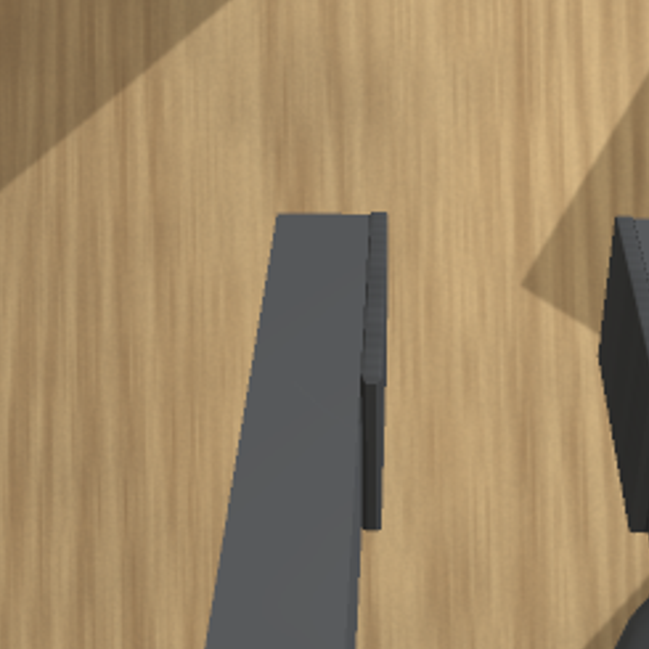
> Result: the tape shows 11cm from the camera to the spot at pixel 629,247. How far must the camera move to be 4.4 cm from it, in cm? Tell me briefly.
That comes to 6.6 cm.
